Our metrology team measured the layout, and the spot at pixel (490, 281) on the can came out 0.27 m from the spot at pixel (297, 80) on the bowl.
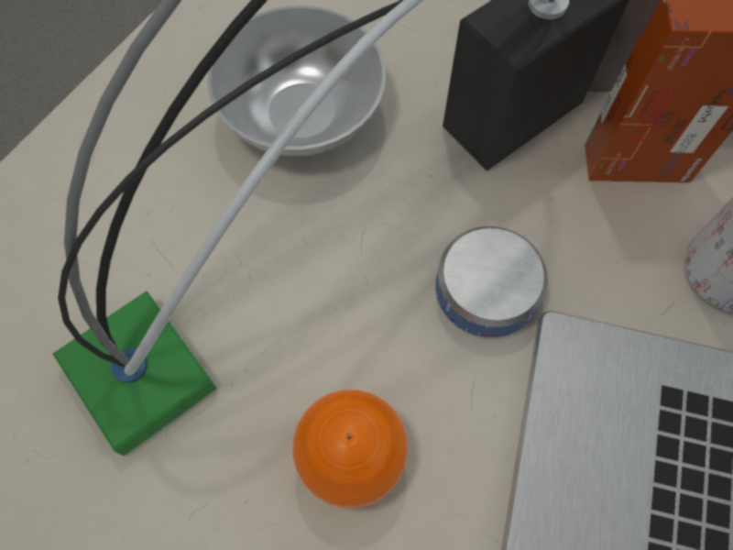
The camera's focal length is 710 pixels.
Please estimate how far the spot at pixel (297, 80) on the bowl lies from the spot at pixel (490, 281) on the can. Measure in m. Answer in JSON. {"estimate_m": 0.27}
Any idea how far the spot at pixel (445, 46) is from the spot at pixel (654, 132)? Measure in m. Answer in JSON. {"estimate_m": 0.224}
